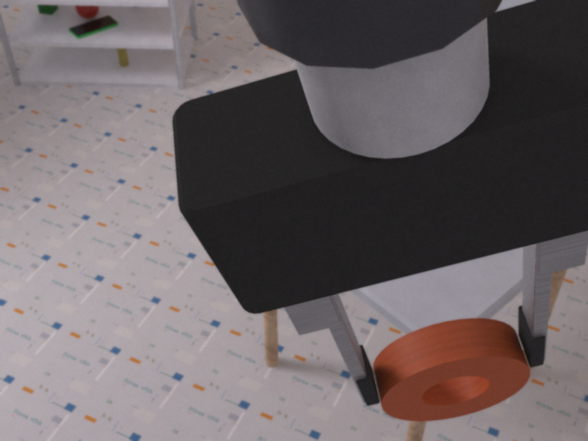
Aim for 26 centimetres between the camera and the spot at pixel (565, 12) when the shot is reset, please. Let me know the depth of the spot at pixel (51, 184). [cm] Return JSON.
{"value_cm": 207}
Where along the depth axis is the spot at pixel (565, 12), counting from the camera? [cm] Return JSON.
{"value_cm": 20.6}
